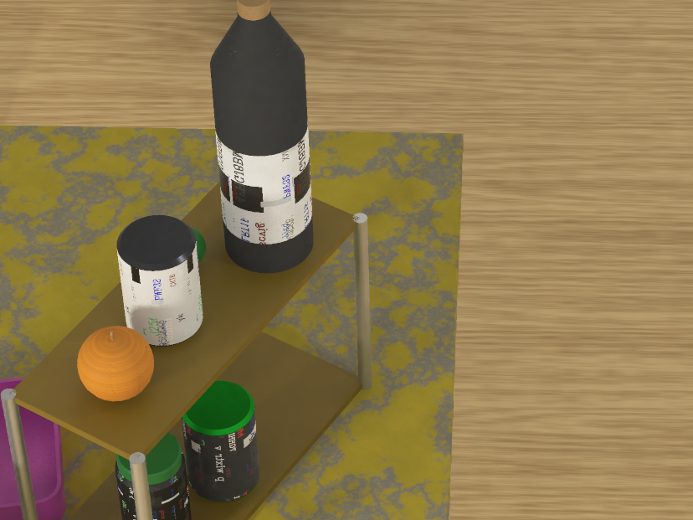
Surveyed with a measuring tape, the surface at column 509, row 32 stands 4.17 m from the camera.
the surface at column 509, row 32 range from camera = 4.17 m
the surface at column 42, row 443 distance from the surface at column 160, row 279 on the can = 0.38 m
